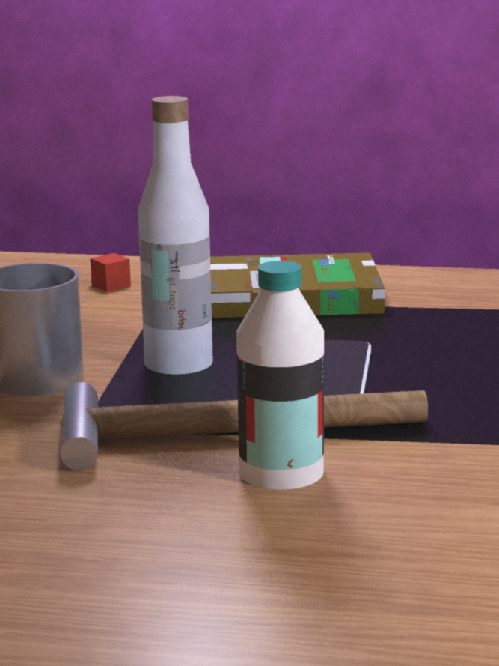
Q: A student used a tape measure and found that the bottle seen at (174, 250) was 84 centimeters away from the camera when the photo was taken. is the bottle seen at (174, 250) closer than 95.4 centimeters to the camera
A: yes
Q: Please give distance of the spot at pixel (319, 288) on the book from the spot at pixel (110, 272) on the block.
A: 16.2 centimeters
